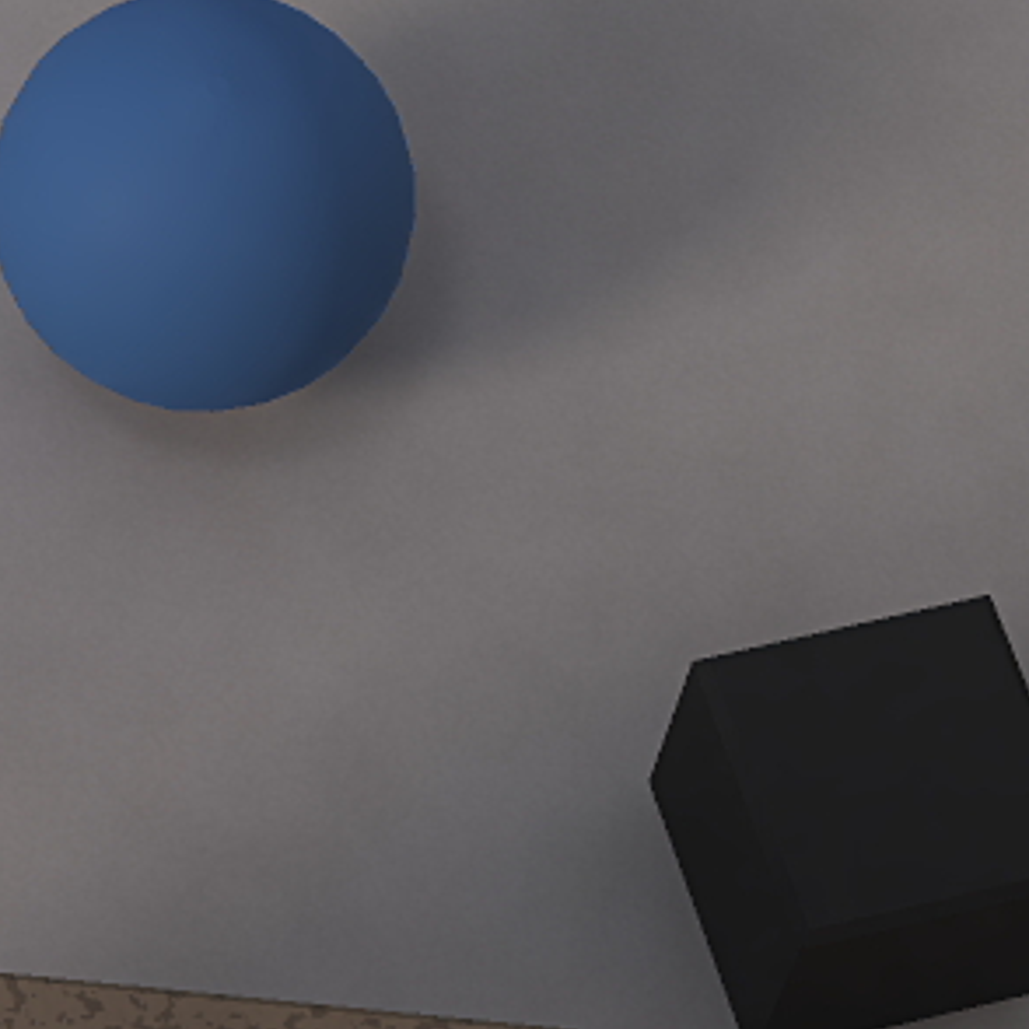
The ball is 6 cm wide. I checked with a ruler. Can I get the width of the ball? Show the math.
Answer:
Actual span ~ 6.0 cm (given)
Answer: 6.0 cm
